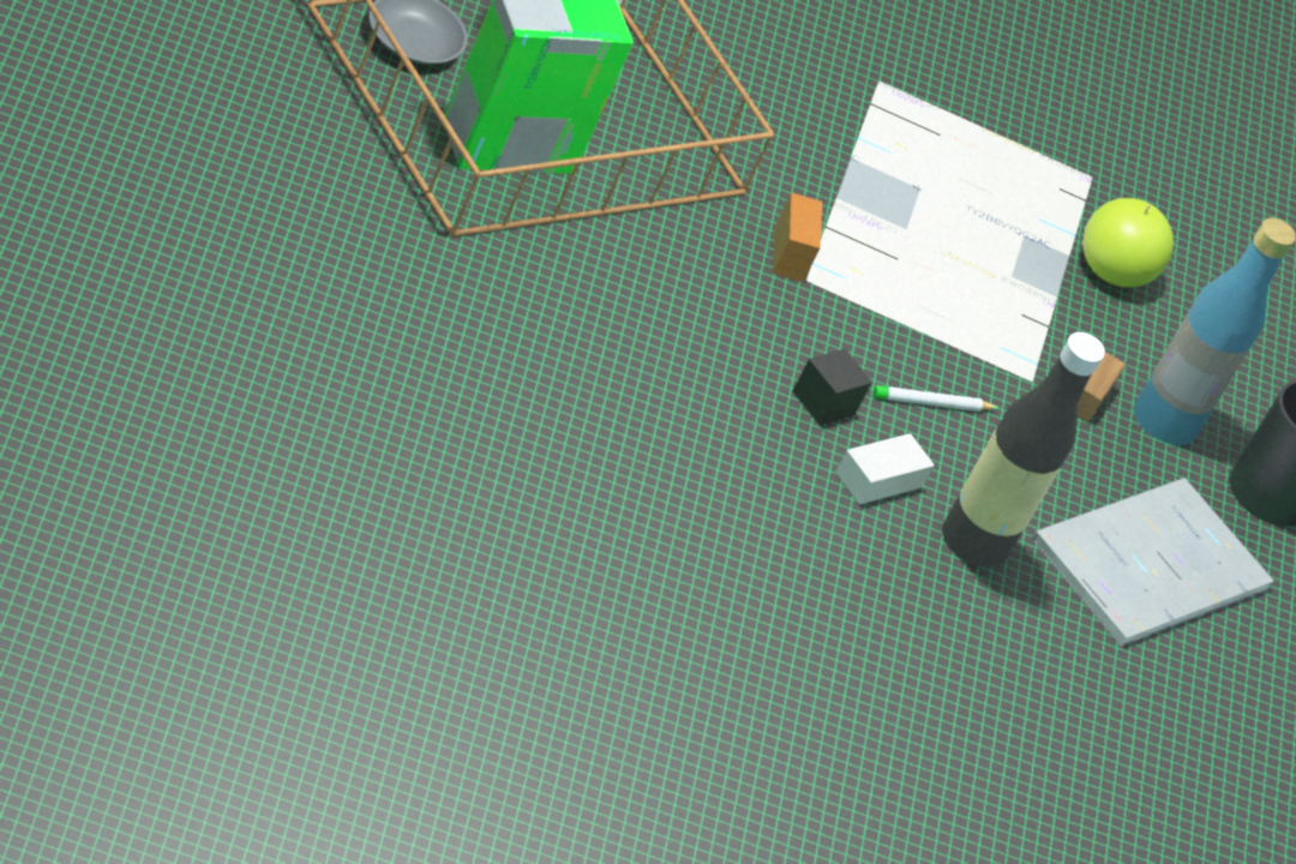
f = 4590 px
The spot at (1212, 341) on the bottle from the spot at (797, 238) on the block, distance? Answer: Measured point to point, the spot at (1212, 341) on the bottle and the spot at (797, 238) on the block are 0.36 m apart.
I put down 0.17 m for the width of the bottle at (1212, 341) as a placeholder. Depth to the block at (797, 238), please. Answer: Relative to the camera, the block at (797, 238) sits at a depth of 3.85 m.
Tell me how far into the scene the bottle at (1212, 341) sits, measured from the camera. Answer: Relative to the camera, the bottle at (1212, 341) sits at a depth of 3.82 m.
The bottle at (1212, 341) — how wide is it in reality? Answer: In reality, the bottle at (1212, 341) is 0.06 m wide.
